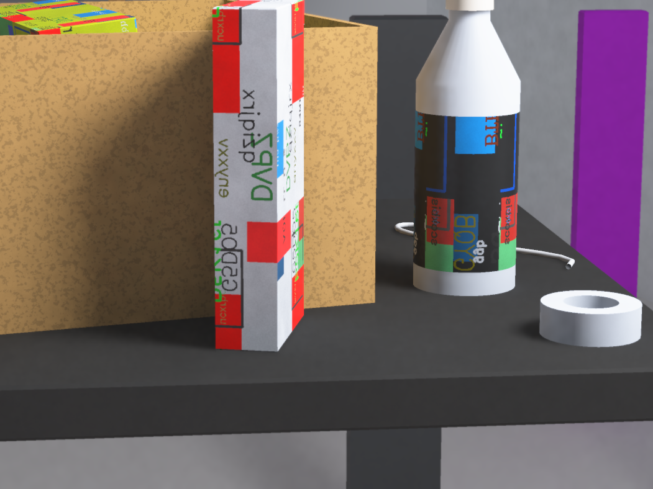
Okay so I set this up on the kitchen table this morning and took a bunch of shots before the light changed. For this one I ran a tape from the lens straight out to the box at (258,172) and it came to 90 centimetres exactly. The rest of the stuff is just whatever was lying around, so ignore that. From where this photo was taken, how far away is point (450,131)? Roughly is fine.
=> 103 centimetres
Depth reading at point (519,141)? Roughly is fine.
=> 539 centimetres
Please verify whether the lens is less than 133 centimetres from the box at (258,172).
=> Yes
